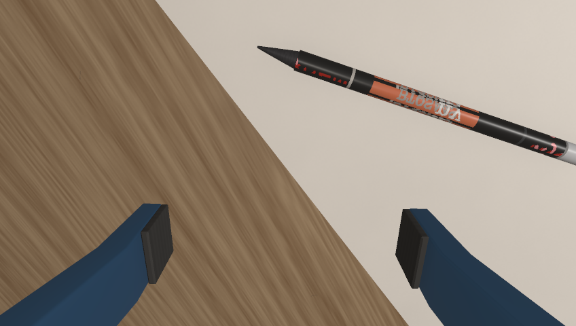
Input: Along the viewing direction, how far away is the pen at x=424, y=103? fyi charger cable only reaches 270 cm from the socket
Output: 12.6 cm
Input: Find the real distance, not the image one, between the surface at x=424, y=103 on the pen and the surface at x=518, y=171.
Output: 5.6 cm
